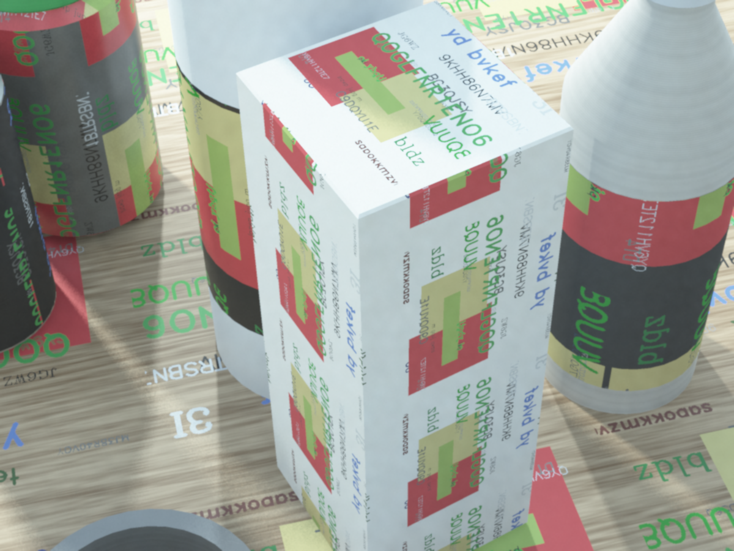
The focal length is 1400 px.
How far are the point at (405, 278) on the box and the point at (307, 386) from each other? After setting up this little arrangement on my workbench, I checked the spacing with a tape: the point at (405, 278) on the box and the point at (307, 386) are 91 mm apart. 91 mm
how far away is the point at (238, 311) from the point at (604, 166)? approximately 157 mm
